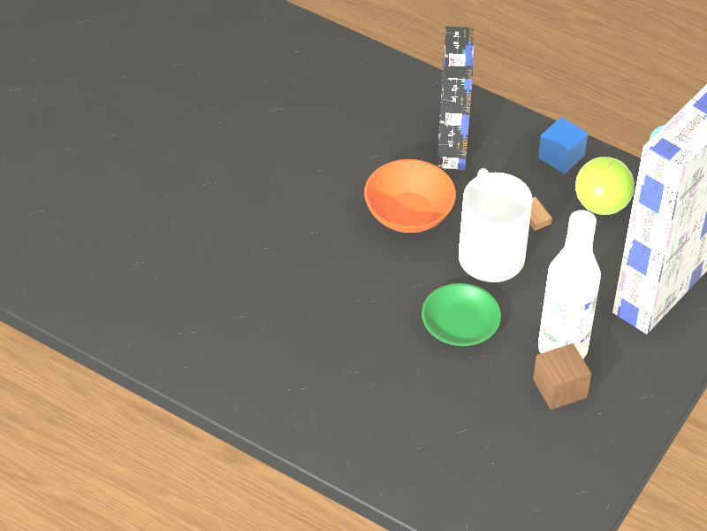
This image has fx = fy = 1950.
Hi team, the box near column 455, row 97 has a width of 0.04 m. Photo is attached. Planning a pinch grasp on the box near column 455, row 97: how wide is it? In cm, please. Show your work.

Actual size = 4.0 cm (from the question)
Answer: 4.0 cm
